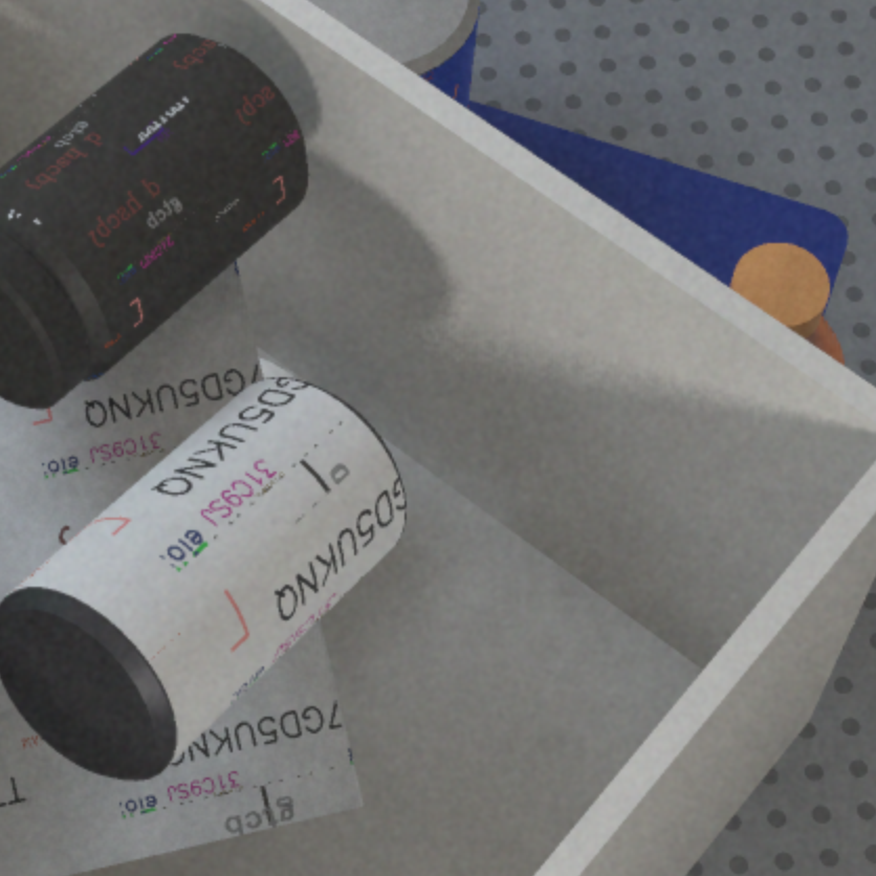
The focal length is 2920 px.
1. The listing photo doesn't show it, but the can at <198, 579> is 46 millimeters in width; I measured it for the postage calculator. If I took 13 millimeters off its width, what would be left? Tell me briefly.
That would be 33 millimeters.
